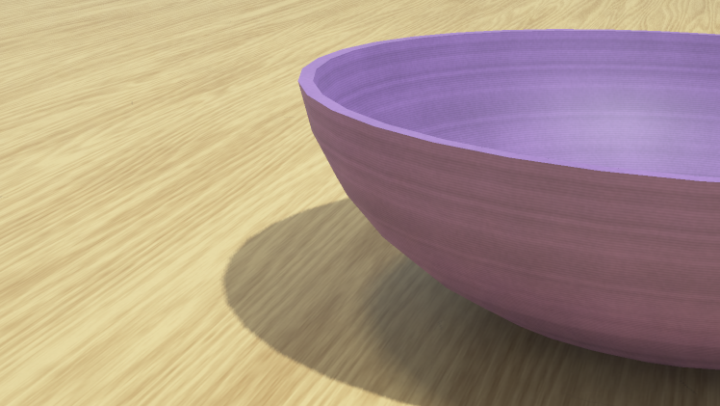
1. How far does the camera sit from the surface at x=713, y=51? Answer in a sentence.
The depth of the surface at x=713, y=51 is 0.34 m.
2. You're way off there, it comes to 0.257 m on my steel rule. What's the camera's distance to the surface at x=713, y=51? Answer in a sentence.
The depth of the surface at x=713, y=51 is 0.257 m.
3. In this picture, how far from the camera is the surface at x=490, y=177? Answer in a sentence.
The camera sees the surface at x=490, y=177 at a depth of 0.151 m.
